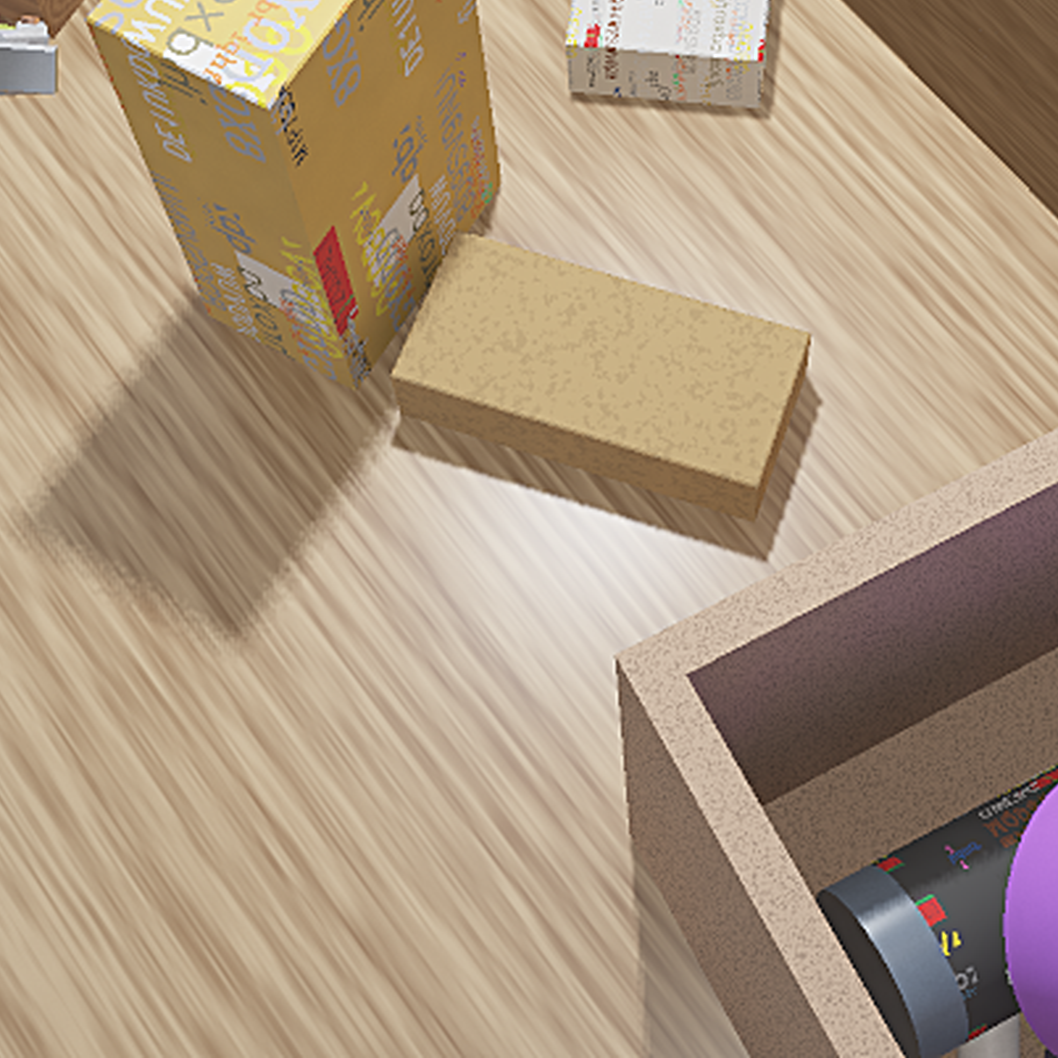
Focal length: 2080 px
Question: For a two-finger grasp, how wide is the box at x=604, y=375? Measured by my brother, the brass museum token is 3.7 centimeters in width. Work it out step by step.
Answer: Depth ≈ 70.6 cm
Endpoints: (570, 463), (626, 279)
Span in the image = √((626 − 570)² + (463 − 279)²) = 192 px
Actual span = depth × span in the image / focal length = 70.6 × 192 / 2080 = 6.5 cm
